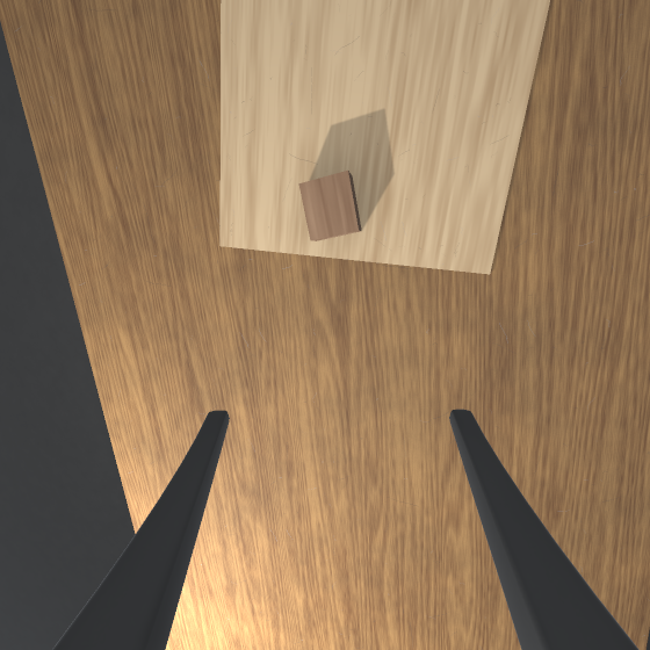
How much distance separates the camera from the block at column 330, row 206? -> 24.5 centimeters.
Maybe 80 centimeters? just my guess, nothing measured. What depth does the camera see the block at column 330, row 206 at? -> 24.5 centimeters.
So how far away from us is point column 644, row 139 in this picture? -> 21.2 centimeters.
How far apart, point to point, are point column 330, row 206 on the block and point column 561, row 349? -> 21 centimeters.
